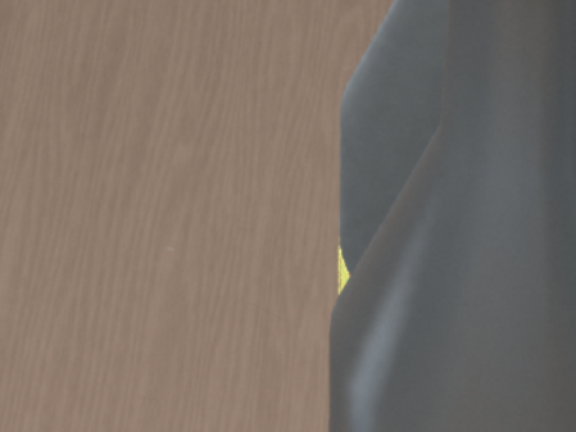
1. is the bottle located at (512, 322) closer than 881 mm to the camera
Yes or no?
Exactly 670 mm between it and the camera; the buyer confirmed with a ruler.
Yes
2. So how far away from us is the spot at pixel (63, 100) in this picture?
1874 mm
